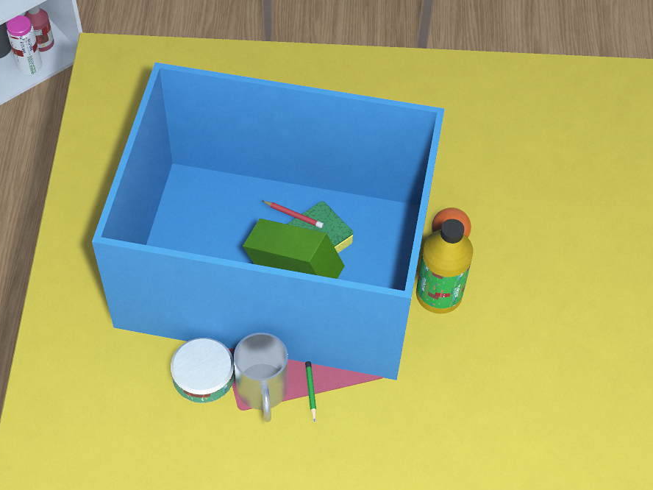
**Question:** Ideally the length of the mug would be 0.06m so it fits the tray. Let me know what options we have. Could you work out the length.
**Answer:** Somewhere around 0.1m.

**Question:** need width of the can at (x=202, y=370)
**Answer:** Approximately 0.08m.

